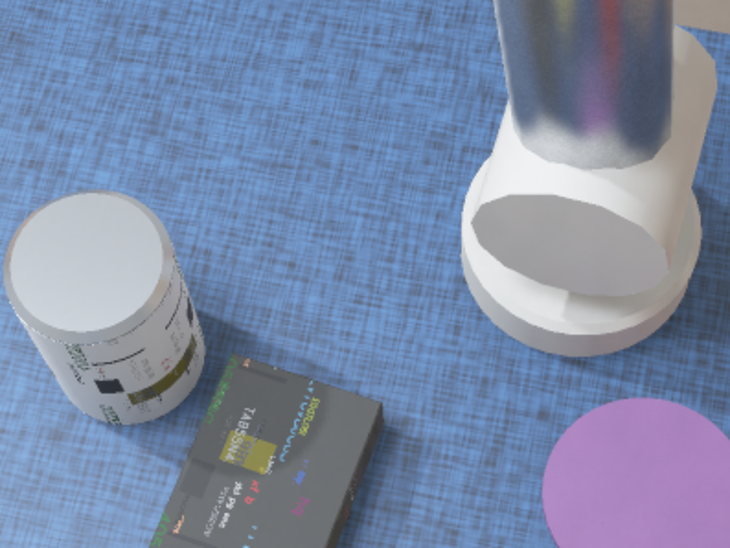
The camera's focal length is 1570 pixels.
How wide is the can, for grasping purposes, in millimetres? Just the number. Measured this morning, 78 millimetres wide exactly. 78
